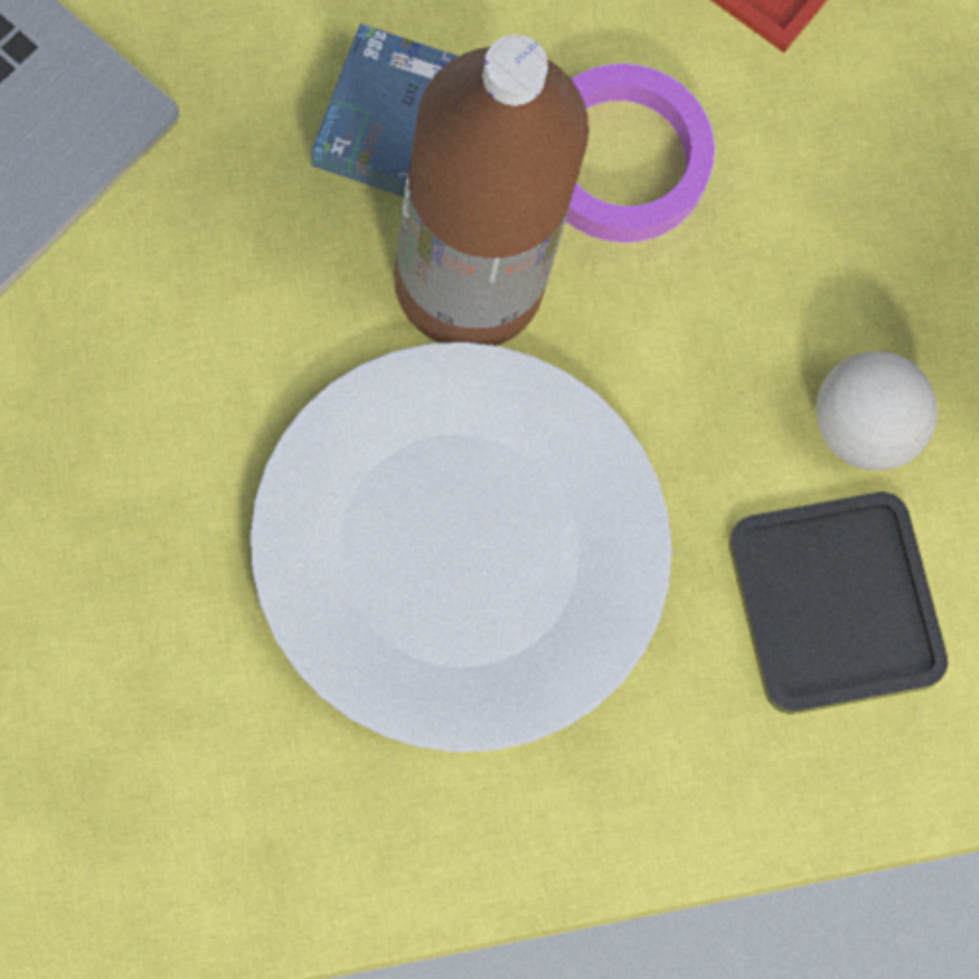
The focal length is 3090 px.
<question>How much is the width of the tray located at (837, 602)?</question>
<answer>Something like 0.1 m.</answer>
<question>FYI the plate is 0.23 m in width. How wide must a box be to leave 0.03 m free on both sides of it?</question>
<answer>That comes to 0.29 m.</answer>
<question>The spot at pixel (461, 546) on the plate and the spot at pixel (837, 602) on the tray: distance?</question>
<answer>Straight line: 0.21 m.</answer>
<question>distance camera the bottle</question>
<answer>That's 1.54 m.</answer>
